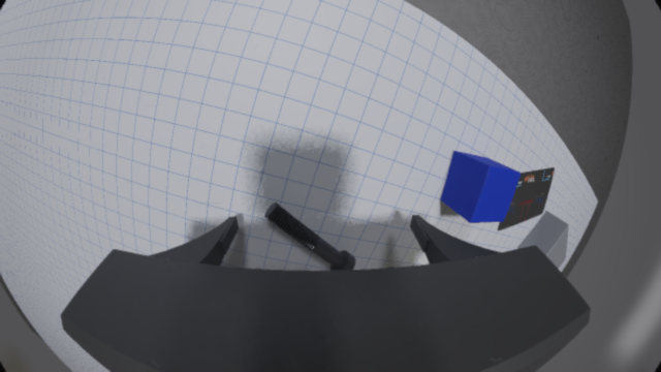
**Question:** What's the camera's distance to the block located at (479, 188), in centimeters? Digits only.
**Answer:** 10.5

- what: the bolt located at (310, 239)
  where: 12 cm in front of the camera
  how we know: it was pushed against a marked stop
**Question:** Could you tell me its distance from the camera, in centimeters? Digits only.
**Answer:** 12

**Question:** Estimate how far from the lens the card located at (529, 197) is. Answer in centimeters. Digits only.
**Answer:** 16.1

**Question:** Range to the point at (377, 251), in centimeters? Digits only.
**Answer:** 14.7

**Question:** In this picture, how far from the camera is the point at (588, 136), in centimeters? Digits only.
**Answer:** 110.2

